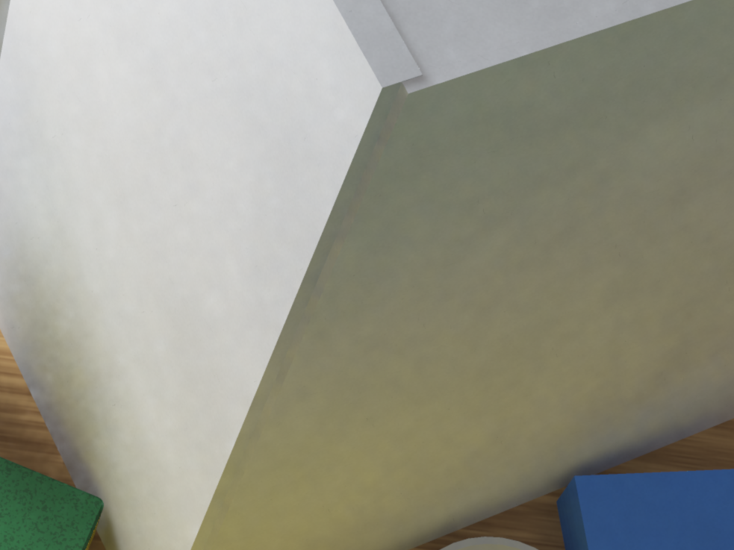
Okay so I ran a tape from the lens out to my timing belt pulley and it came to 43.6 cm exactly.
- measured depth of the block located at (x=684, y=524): 103.4 cm
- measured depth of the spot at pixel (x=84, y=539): 97.2 cm
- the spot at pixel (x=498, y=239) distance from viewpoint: 77.3 cm
